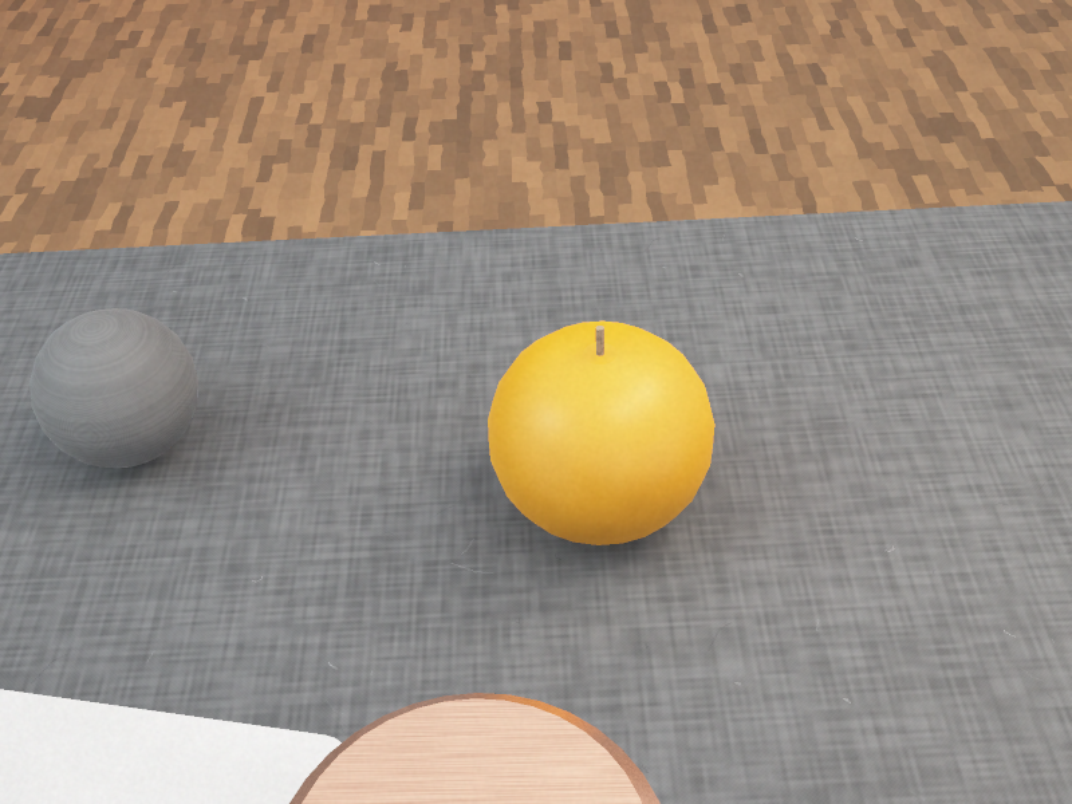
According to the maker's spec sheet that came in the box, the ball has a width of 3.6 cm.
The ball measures 3.6 cm across.
